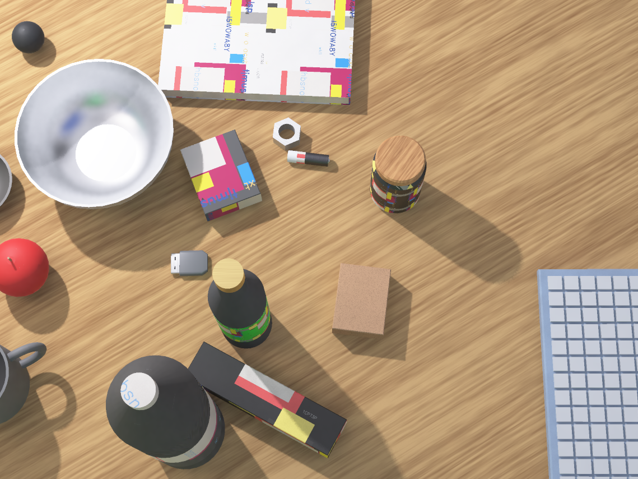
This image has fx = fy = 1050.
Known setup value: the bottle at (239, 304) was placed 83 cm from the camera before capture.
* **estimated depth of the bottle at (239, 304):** 83 cm
